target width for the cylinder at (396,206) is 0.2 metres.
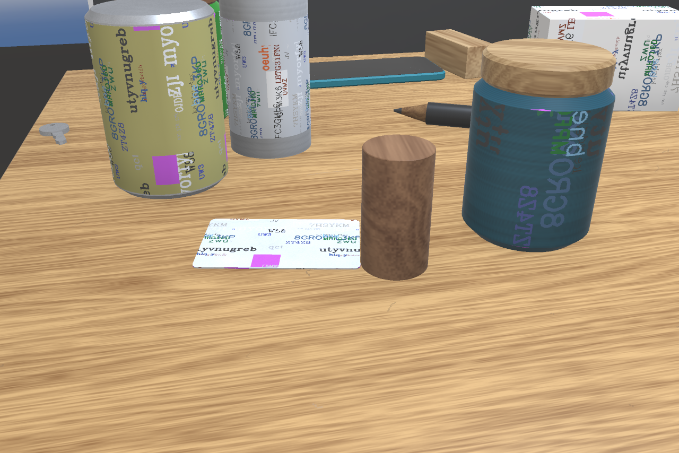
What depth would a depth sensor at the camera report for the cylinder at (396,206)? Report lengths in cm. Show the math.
Actual size ≈ 3.3 cm
Edges: (361, 206), (431, 209)
Apparent size = sqrt((431 - 361)^2 + (209 - 206)^2) = 70 px
Focal length ≈ 650 px
Depth = focal length * actual size / apparent size = 650 * 3.3 / 70 = 30.6 cm
